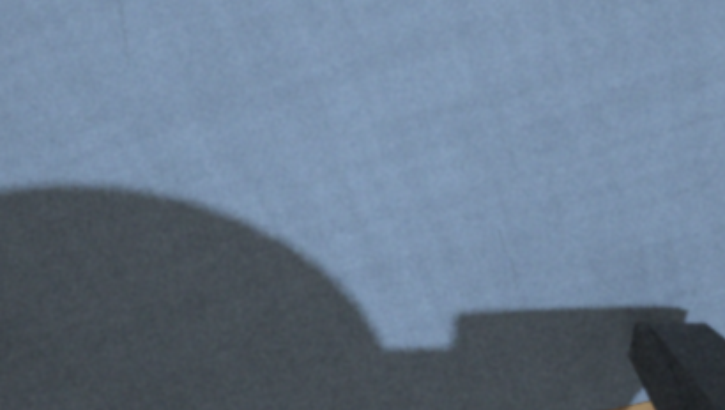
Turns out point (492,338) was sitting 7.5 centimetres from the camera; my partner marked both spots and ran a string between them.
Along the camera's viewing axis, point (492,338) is 7.5 centimetres out.
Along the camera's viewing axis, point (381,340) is 7.4 centimetres out.
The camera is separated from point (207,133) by 6 centimetres.
